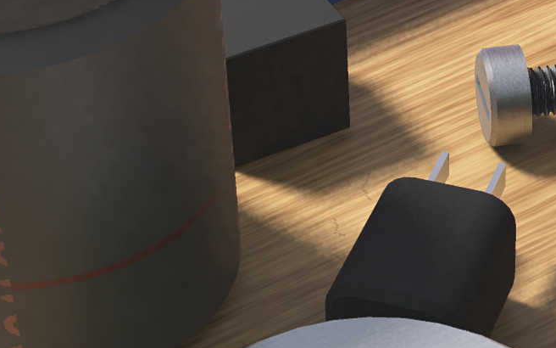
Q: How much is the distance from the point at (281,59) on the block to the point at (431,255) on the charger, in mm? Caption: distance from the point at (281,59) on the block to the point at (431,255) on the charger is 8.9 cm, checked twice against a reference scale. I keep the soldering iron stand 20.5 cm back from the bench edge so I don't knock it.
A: 89 millimetres.
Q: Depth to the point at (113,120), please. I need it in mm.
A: 453 millimetres.
